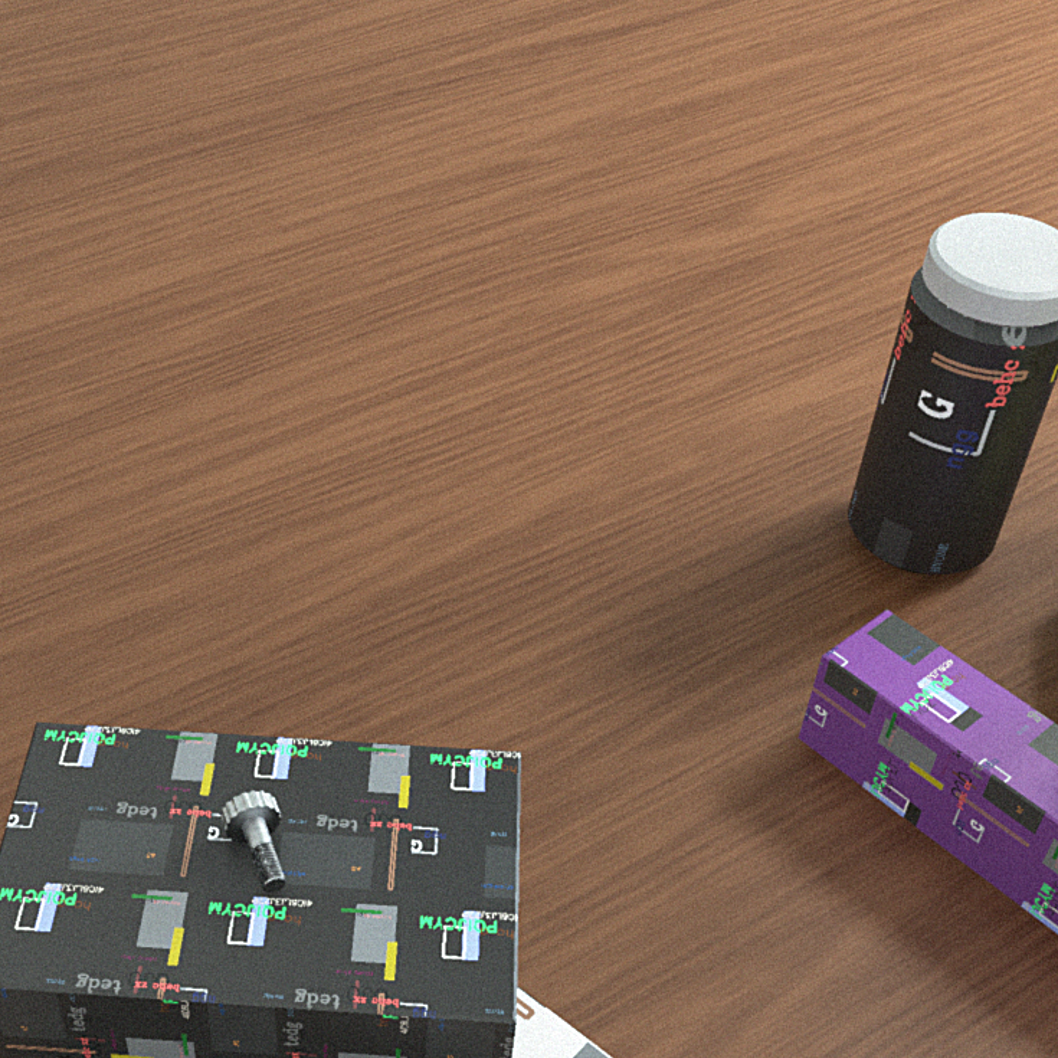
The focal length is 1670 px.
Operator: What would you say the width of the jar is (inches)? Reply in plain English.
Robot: About 2.3 in.
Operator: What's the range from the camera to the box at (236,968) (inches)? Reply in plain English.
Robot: Somewhere near 15.5 in.
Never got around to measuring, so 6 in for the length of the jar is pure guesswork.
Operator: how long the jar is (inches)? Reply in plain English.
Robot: It's about 5.6 in long.
